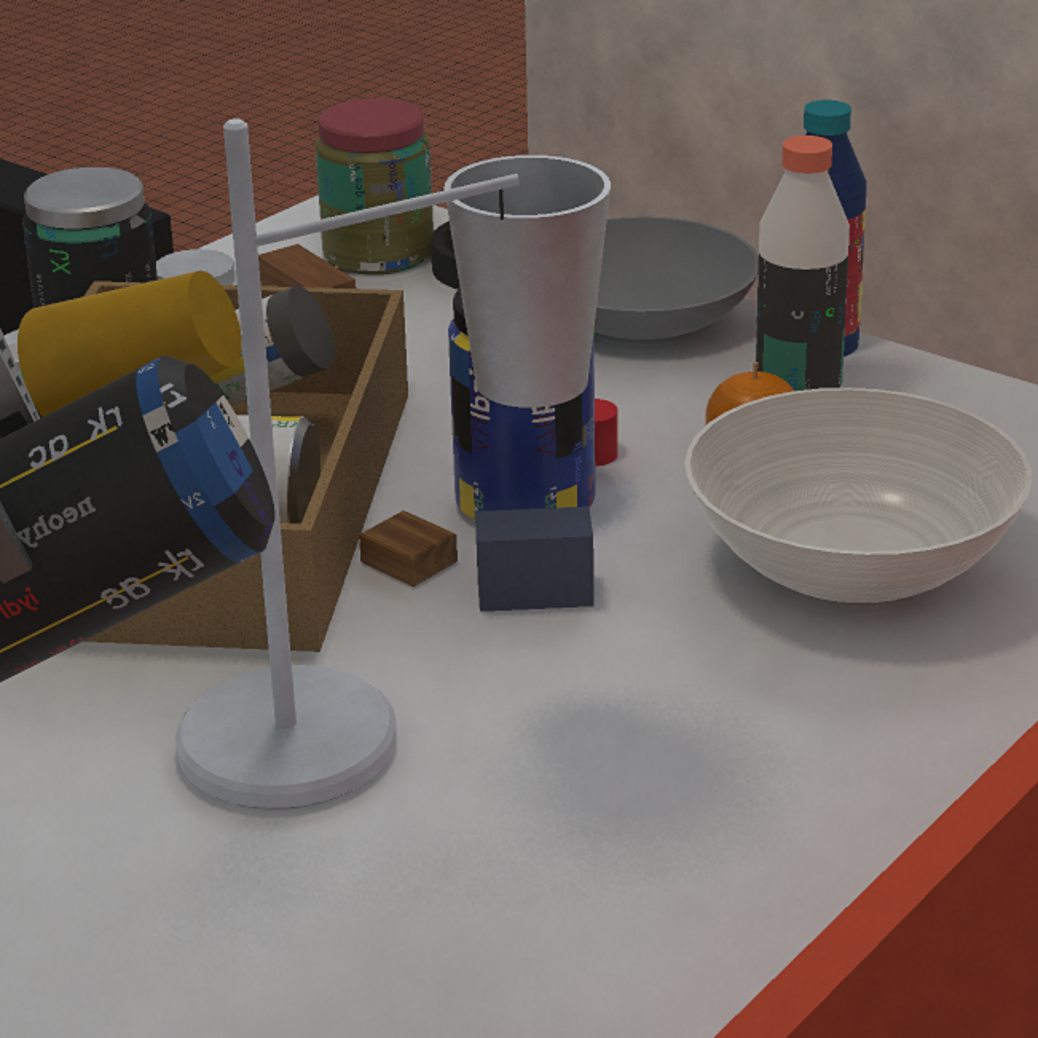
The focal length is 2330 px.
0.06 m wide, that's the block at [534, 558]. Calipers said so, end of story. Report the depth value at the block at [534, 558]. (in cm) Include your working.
Real size: about 6.0 cm (your figure)
Edge pixels: (476, 561), (591, 556)
Apparent size = sqrt((591 - 476)^2 + (561 - 556)^2) = 115 px
Depth = focal length * real size / apparent size = 2330 * 6.0 / 115 = 121.6 cm
